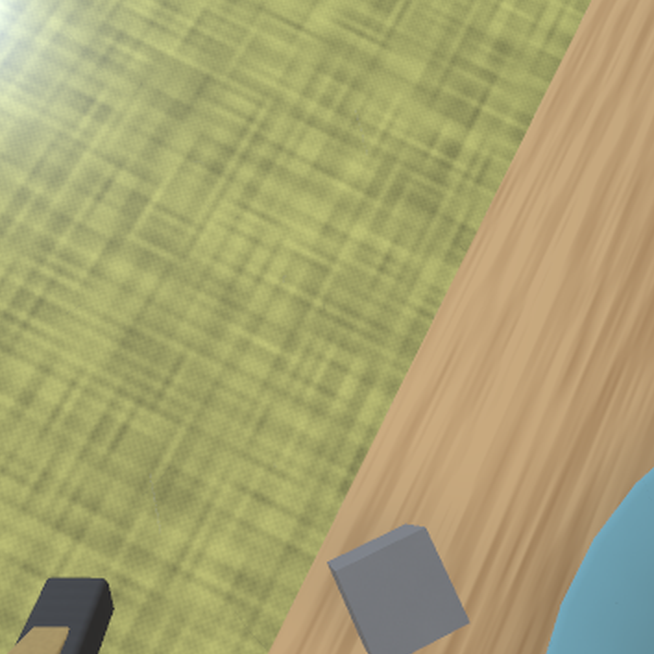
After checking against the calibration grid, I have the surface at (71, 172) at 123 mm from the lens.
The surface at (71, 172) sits 123 mm from the camera.
